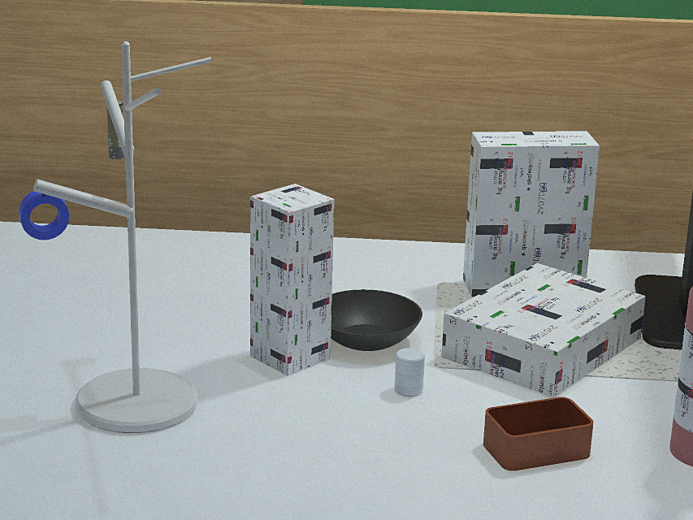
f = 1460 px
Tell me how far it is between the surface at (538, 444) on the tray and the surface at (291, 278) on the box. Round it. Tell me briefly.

Somewhere around 0.4 m.

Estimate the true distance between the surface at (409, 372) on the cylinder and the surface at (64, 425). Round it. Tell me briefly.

Straight line: 0.4 m.

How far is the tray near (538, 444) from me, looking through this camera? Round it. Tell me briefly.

The depth is 1.5 m.

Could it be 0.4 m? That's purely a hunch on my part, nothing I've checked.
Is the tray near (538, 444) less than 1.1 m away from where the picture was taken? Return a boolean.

False

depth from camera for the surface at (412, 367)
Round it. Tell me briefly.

Approximately 1.7 m.

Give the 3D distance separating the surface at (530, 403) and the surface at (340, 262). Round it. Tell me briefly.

It comes to 0.5 m.

